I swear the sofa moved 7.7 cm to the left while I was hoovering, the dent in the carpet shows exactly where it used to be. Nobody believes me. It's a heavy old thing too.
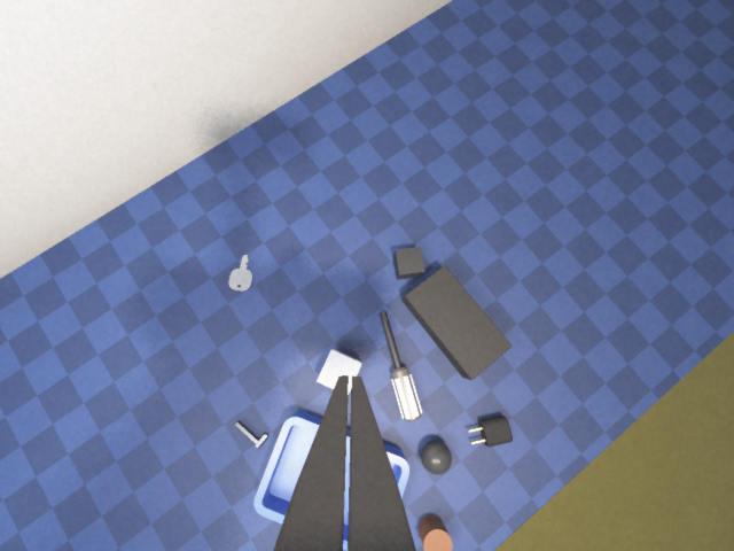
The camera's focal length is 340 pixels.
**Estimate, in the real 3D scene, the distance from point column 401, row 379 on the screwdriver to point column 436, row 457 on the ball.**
8.5 cm

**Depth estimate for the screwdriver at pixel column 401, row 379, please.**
38.5 cm

